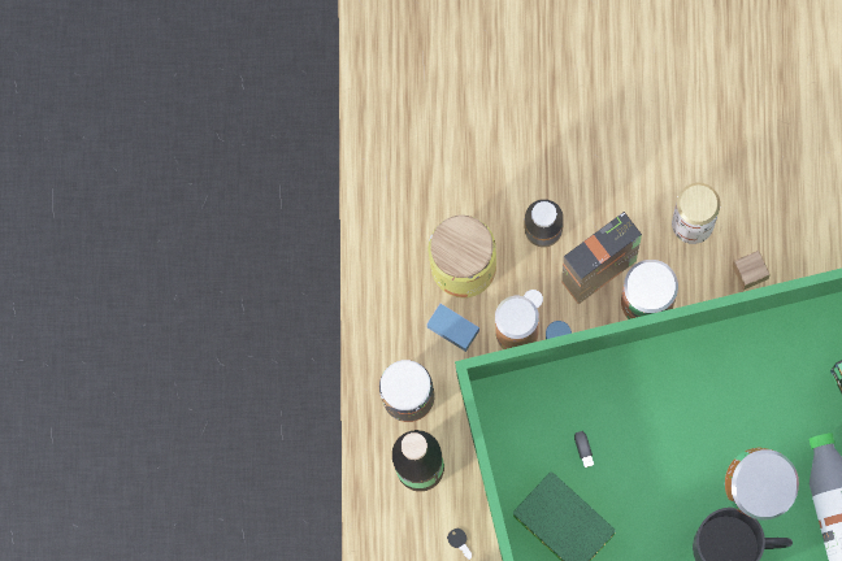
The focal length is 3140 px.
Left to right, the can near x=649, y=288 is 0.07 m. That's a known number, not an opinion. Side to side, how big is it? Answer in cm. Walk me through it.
Actual span = 7.0 cm (given)
So the width is 7.0 cm.
